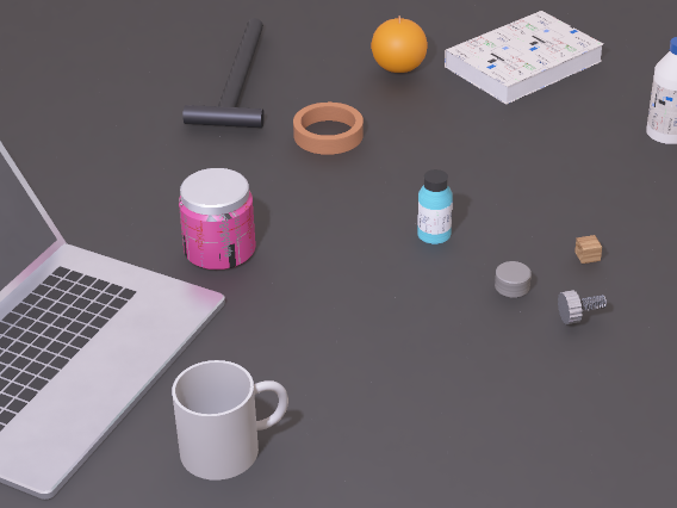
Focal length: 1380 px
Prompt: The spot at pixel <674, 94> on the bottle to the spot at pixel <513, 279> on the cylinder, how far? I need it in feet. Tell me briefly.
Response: I get 1.4 ft.

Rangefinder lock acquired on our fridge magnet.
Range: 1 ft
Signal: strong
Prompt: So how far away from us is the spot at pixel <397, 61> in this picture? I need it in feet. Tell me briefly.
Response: Somewhere near 6.6 ft.

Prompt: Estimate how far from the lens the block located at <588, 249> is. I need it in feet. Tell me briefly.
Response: Depth: 5.5 ft.

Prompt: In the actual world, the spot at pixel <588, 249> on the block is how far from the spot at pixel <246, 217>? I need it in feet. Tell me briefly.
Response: Just about 1.4 ft.

